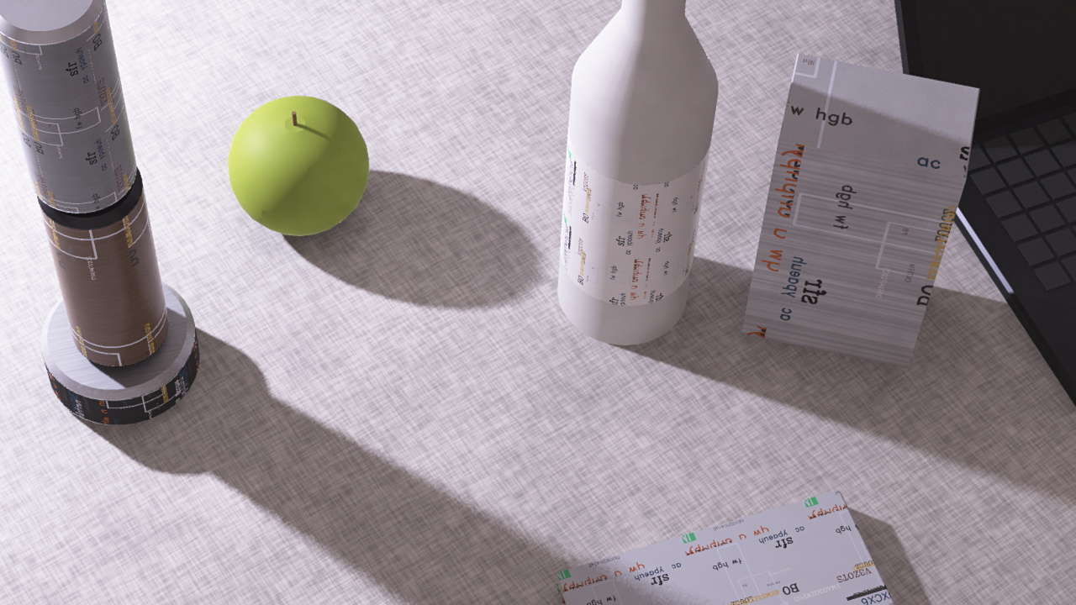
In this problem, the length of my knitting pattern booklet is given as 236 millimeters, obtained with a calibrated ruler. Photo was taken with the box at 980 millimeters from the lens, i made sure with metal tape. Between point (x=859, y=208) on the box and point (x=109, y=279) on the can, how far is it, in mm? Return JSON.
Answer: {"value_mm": 333}
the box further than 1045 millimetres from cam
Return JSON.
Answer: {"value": false}
